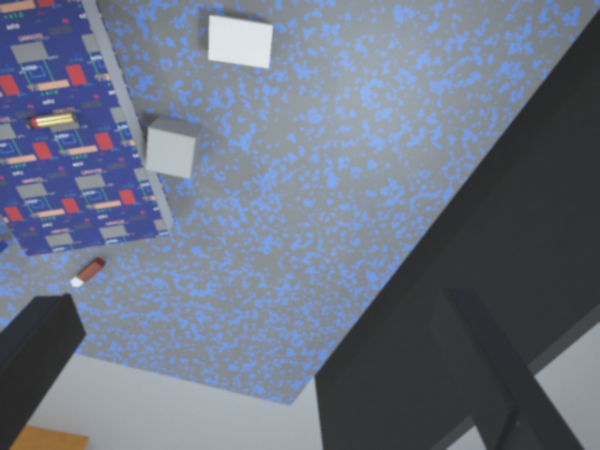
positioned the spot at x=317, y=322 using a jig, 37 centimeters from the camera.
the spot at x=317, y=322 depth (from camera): 37 centimeters
